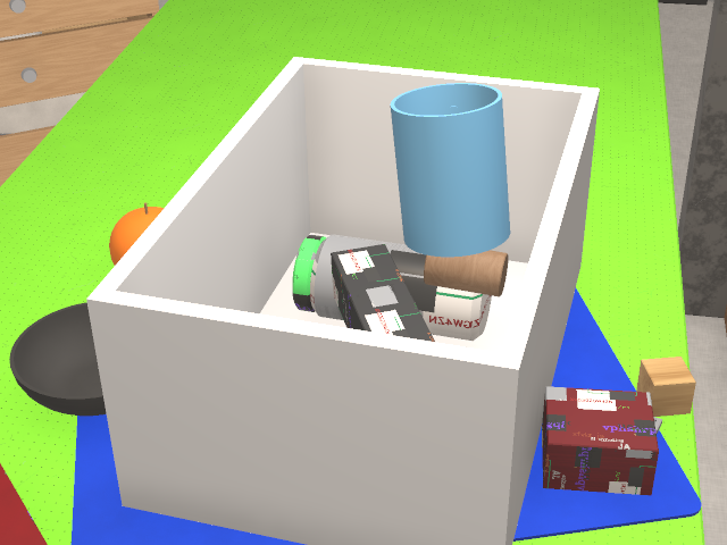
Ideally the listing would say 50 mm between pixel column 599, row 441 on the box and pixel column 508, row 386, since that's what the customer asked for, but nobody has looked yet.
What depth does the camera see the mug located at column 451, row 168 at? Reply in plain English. Its depth is about 825 mm.
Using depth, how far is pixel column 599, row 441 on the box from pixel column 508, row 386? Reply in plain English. That's roughly 163 mm.
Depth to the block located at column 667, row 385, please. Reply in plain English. About 844 mm.
